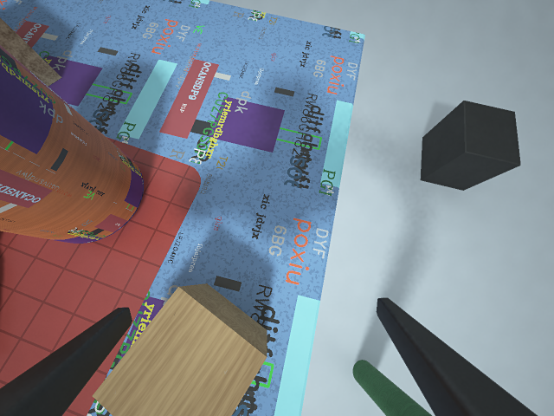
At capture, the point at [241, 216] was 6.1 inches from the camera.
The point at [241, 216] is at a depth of 6.1 inches.
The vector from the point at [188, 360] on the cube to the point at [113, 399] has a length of 1.1 inches.
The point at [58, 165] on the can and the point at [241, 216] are 3.7 inches apart.
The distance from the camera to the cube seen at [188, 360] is 3.5 inches.
